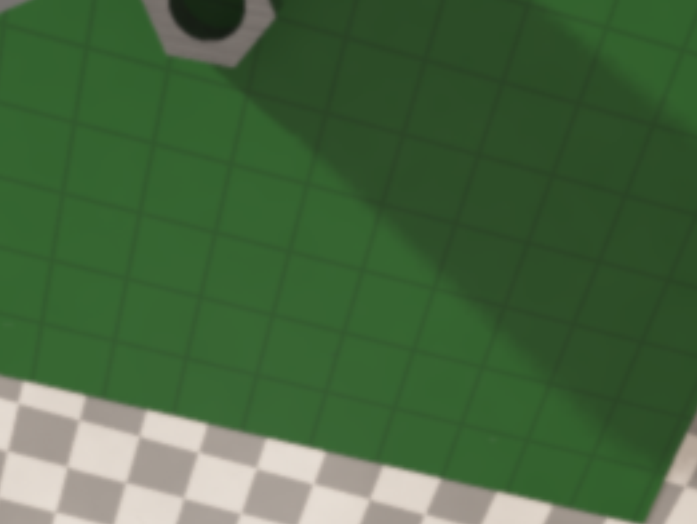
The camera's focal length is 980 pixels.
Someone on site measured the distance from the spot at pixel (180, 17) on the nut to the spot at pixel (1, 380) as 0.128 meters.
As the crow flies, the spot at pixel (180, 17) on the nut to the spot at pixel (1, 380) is 0.128 meters.
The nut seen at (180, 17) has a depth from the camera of 0.238 meters.
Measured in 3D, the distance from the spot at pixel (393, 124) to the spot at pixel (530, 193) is 0.042 meters.
